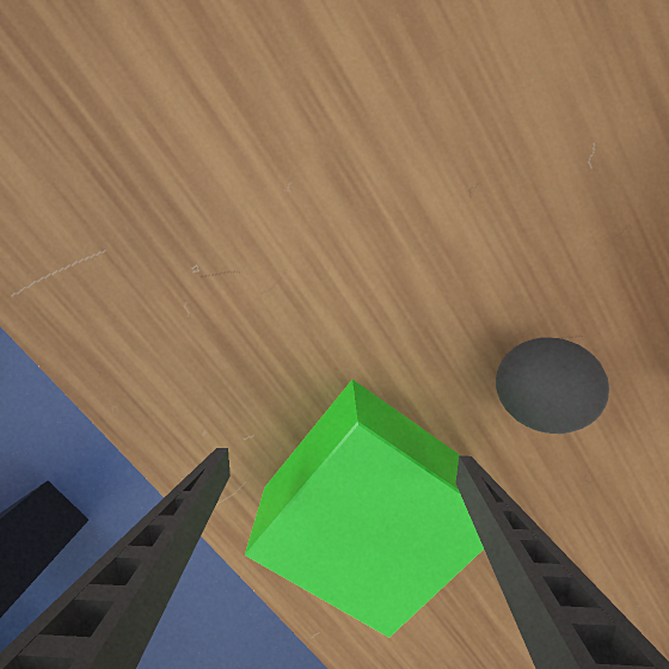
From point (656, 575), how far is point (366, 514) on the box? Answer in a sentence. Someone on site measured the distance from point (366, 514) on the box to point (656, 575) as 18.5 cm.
The 3D distance between point (366, 514) on the box and point (656, 575) comes to 18.5 cm.

